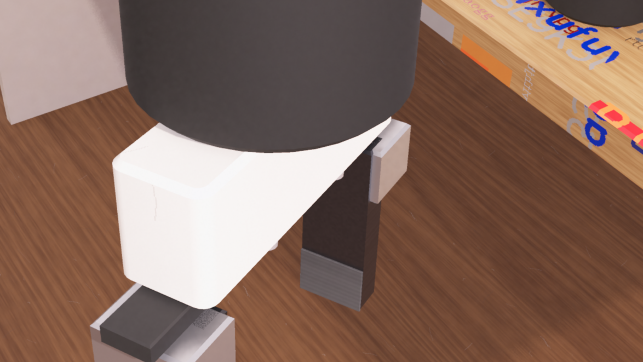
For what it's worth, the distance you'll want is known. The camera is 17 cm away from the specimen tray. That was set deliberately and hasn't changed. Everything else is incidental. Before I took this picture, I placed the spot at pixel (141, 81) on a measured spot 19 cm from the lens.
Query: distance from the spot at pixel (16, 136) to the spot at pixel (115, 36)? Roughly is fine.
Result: roughly 21 cm
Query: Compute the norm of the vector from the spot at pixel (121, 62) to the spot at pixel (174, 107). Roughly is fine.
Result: roughly 149 cm
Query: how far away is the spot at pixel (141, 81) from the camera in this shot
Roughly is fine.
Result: 19 cm
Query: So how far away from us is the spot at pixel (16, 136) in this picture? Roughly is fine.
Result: roughly 156 cm
